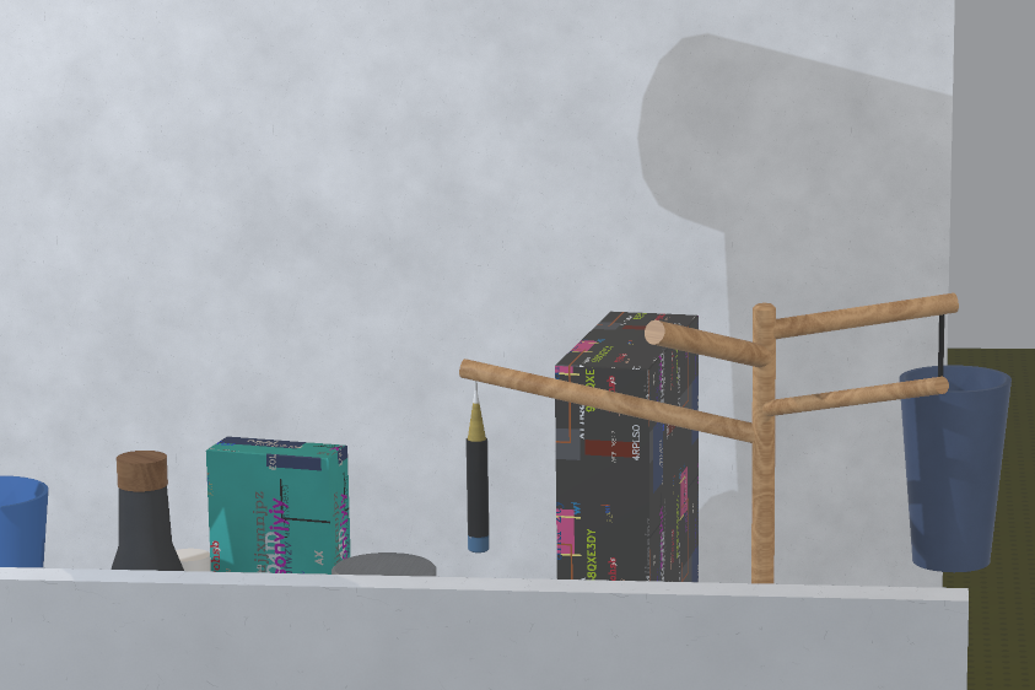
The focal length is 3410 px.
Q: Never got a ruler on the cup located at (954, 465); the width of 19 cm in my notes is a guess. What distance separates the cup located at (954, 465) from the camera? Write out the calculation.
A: Real size ≈ 5.6 cm
Opposite edges: (905, 462), (1000, 474)
Apparent size = √((1000 - 905)² + (474 - 462)²) = 96 px
Distance = focal length · real size / apparent size = 3410 · 5.6 / 96 = 198.9 cm
